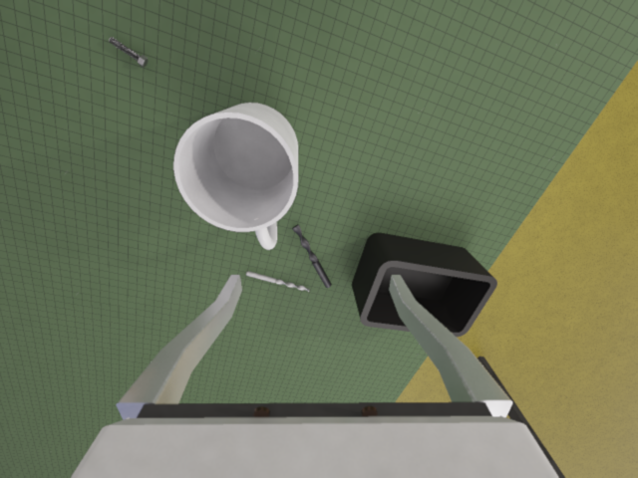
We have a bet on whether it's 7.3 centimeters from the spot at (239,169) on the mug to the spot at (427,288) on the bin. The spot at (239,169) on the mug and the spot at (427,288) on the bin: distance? Around 27.4 centimeters, point to point.
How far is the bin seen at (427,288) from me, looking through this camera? Depth: 37.8 centimeters.
